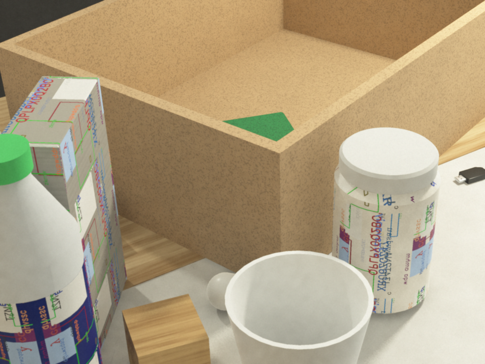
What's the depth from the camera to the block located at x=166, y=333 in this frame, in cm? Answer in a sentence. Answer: The block located at x=166, y=333 sits 51.5 centimetres from the camera.
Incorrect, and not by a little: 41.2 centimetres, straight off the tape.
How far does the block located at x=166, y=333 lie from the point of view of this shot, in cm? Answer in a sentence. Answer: The depth of the block located at x=166, y=333 is 41.2 centimetres.
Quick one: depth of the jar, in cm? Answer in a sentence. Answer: In camera coordinates, the jar has a depth of 42.7 centimetres.
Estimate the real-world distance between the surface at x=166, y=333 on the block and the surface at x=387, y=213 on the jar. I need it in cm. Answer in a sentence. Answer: The straight-line distance between the surface at x=166, y=333 on the block and the surface at x=387, y=213 on the jar is 12.7 centimetres.
